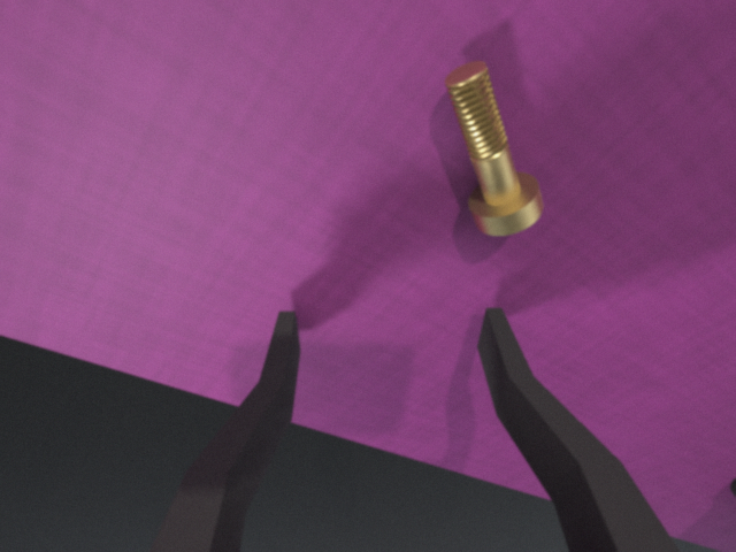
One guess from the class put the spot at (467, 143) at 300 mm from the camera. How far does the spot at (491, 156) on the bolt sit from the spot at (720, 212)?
90 mm
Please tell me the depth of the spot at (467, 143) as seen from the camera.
110 mm
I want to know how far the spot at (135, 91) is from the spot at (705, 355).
238 mm
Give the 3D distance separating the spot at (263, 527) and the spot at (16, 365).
1466 mm
